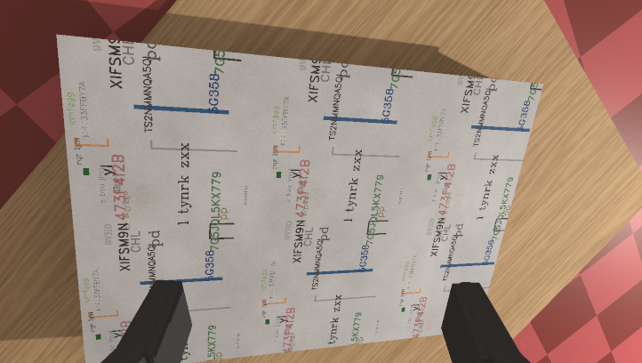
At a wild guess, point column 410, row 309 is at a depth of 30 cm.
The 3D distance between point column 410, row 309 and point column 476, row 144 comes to 10 cm.
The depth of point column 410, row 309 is 23.7 cm.
